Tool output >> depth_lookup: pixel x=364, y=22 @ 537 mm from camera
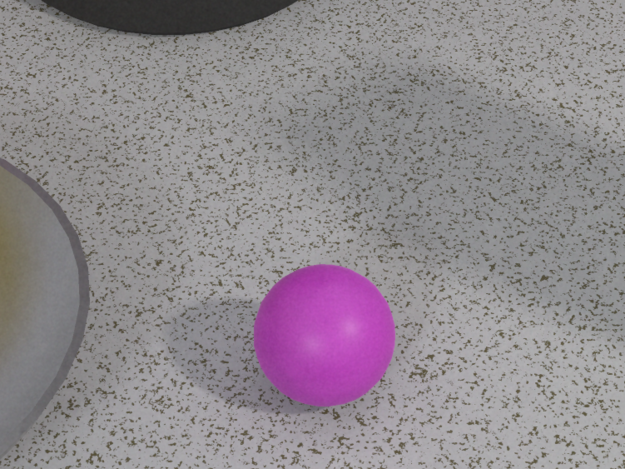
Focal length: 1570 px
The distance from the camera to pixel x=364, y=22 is 537 mm.
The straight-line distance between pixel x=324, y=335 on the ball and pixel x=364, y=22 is 180 mm.
